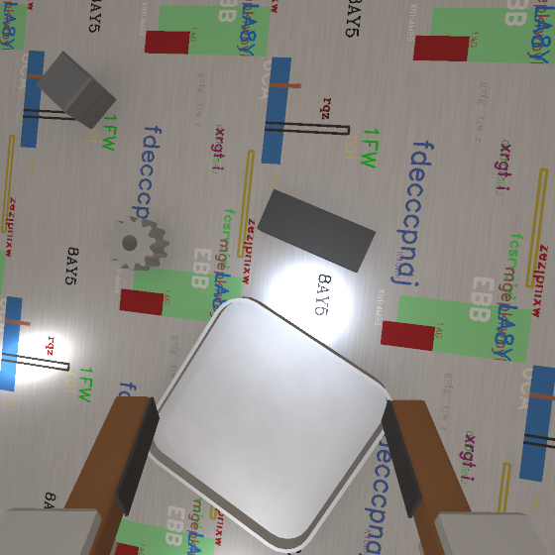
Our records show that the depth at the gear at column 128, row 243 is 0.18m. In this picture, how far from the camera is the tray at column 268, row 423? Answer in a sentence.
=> The depth is 0.18m.
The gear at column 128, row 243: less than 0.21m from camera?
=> yes
